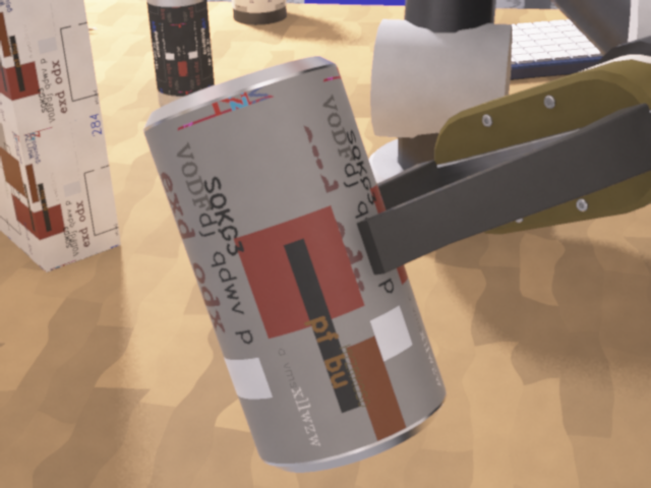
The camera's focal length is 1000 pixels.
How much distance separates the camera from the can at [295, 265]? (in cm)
About 29.8 centimetres

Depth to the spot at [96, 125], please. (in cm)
About 68.1 centimetres

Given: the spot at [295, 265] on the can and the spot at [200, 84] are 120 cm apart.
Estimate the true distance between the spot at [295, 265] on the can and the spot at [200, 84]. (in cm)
120 centimetres

